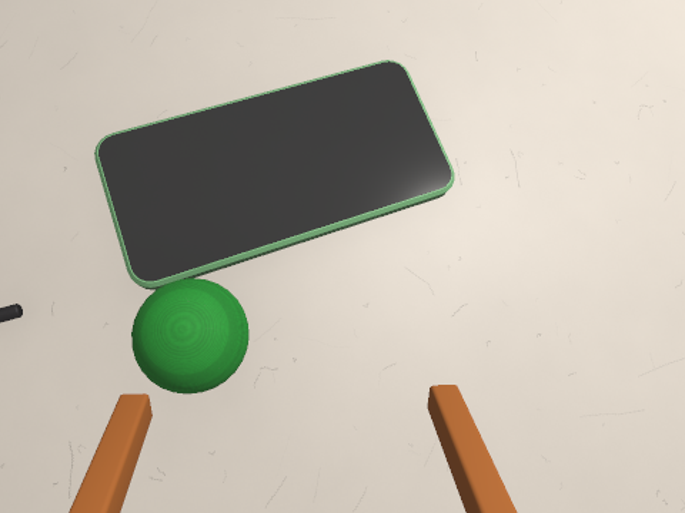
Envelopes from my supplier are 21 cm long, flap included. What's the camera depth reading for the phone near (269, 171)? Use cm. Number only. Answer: 20.2
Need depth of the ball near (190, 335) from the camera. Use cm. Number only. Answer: 15.1
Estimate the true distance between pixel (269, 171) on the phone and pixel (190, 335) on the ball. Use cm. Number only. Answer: 8
